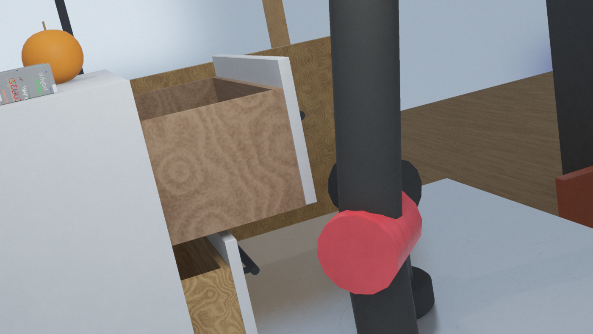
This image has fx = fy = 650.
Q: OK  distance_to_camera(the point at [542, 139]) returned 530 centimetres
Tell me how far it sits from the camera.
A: Based on your figure, 530 centimetres.
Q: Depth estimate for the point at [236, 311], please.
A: 87.1 centimetres from the camera.
